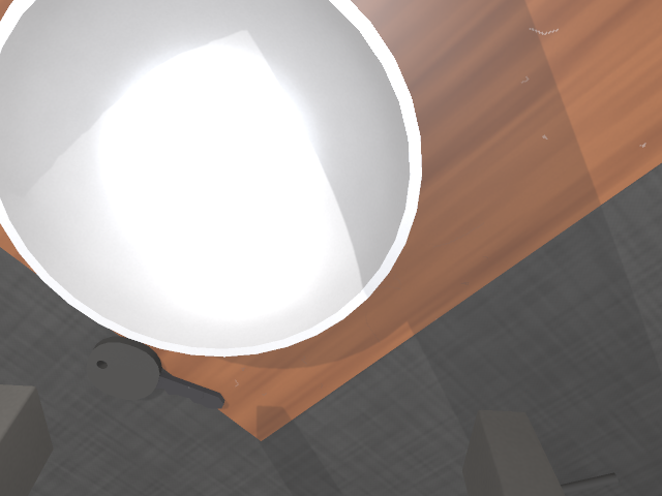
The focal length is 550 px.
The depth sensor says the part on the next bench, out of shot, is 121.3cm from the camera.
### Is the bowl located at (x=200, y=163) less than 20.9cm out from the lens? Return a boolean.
True

